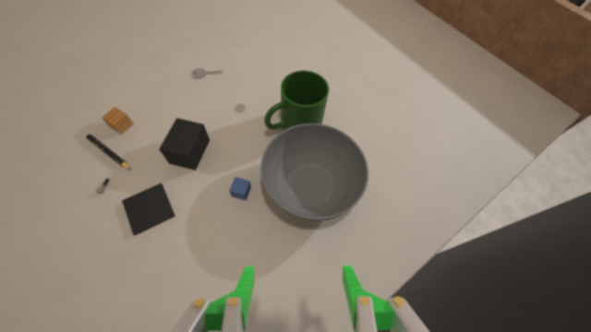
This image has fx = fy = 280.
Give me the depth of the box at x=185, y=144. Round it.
Roughly 43 cm
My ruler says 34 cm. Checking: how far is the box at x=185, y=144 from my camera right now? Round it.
34 cm
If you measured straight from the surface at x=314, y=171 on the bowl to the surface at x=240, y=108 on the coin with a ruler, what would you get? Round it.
Roughly 15 cm
